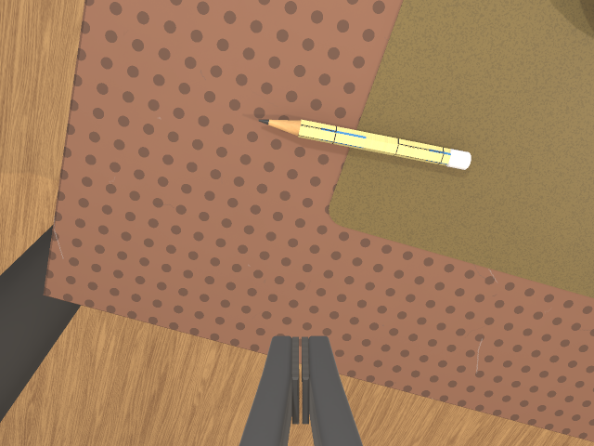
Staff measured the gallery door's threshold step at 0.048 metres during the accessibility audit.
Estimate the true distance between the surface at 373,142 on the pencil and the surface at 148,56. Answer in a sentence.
Measured point to point, the surface at 373,142 on the pencil and the surface at 148,56 are 0.142 metres apart.

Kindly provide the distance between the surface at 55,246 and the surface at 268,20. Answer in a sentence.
The 3D distance between the surface at 55,246 and the surface at 268,20 comes to 0.208 metres.

